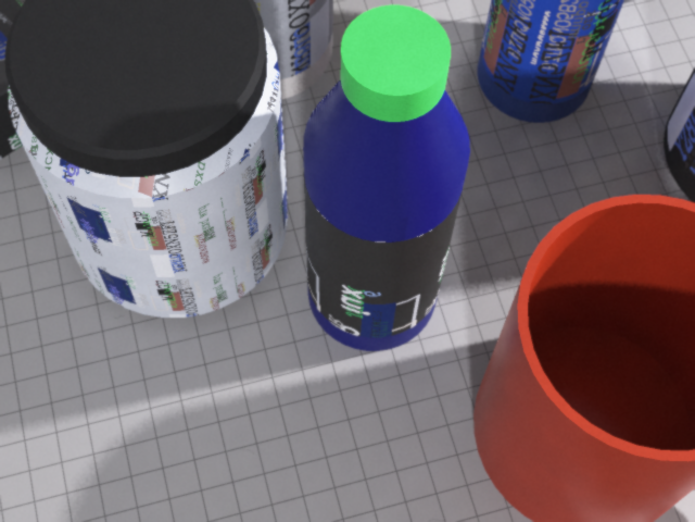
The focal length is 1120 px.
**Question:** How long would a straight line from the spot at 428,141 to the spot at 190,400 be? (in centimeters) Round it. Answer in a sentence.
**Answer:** Measured in 3D, the distance from the spot at 428,141 to the spot at 190,400 is 16 cm.

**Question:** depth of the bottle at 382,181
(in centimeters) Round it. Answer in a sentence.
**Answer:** The distance between the lens and the bottle at 382,181 is 33 cm.

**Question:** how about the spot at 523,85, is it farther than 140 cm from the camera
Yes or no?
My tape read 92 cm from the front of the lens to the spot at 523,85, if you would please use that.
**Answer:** No

